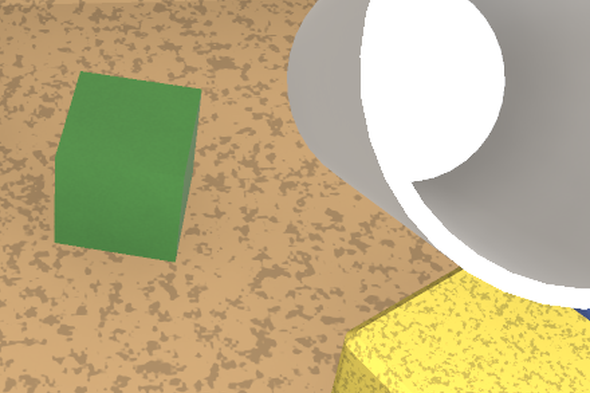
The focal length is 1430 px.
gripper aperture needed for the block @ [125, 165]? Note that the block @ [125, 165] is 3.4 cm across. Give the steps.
Actual size = 3.4 cm, as given
There's nothing to calculate: the width is 3.4 cm.
